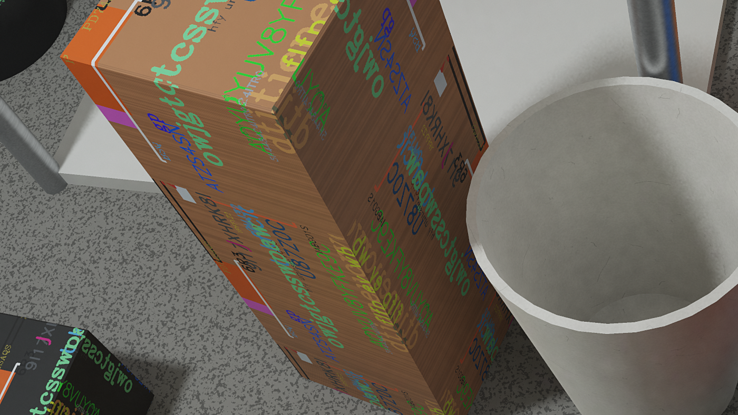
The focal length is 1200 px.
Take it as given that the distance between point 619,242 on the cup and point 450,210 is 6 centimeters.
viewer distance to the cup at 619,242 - 34 centimeters.
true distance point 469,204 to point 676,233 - 8 centimeters.
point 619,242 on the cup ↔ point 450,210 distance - 6 centimeters.
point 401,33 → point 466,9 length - 18 centimeters.
